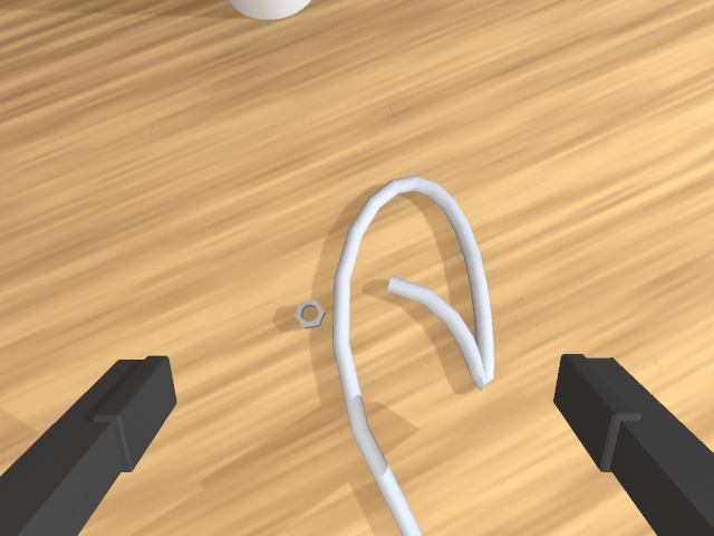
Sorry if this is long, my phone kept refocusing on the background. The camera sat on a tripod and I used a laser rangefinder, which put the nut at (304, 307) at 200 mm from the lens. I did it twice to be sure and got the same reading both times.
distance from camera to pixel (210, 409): 193 mm
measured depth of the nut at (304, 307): 200 mm
